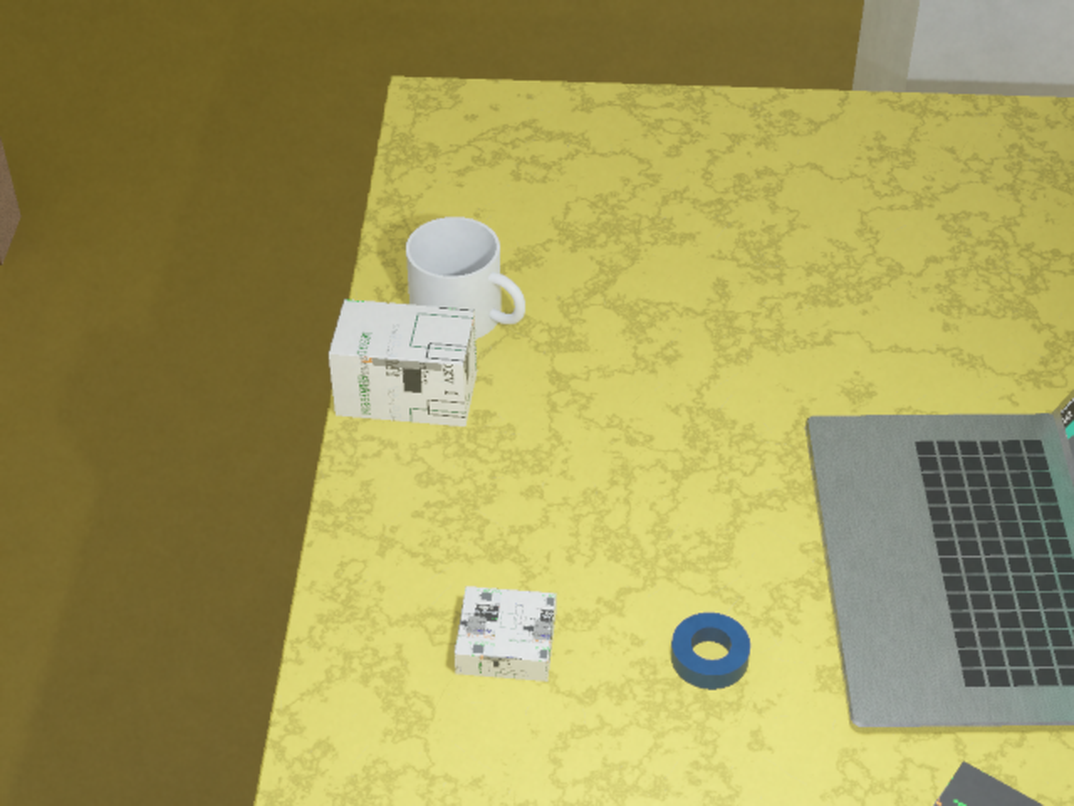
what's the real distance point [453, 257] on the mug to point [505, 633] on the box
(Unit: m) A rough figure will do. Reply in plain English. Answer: About 0.4 m apart.
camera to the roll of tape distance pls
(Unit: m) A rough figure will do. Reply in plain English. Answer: It's roughly 1.5 m from the lens.
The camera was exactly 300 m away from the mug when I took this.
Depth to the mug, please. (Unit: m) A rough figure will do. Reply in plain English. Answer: 300 m can't be right. It looks like about 1.8 m.
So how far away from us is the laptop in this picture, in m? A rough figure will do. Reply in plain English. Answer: About 1.6 m.
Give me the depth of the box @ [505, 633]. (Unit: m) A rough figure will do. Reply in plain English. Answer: Its depth is about 1.5 m.
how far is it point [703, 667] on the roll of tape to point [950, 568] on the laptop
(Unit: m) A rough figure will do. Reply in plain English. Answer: About 0.2 m apart.
